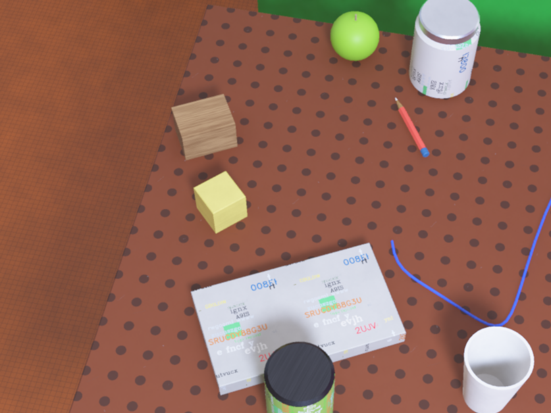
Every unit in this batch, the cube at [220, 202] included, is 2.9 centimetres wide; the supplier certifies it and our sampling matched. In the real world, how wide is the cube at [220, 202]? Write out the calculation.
Physical span = 2.9 cm (given)
Answer: 2.9 cm
